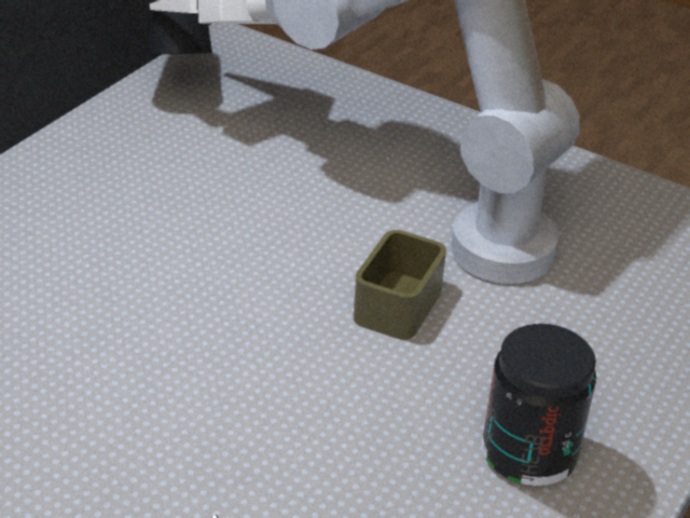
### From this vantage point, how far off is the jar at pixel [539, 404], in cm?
101.8

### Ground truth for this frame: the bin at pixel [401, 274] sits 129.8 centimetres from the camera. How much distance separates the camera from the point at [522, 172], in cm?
120.6

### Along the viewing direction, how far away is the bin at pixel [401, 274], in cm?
129.8

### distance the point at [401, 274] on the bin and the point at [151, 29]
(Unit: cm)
42.8

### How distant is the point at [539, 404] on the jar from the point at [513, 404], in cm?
2.3

